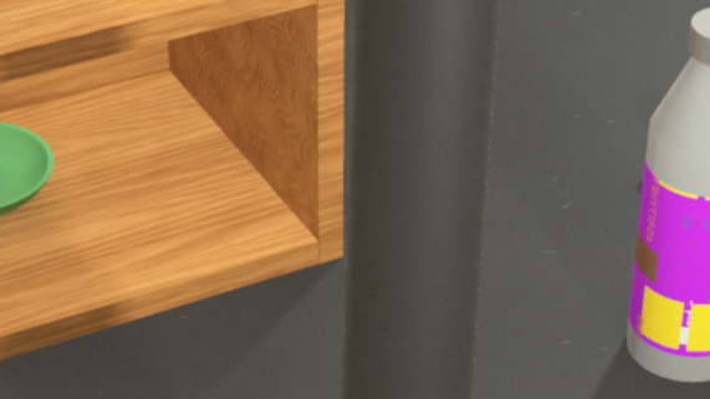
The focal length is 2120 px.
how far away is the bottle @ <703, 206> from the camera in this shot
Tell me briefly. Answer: Estimated at 93.4 centimeters.
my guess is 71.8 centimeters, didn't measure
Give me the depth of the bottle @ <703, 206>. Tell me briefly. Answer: About 93.4 centimeters.
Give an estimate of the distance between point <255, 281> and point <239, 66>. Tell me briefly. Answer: Looks like 11.6 centimeters.
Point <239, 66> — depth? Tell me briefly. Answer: Close to 109.2 centimeters.
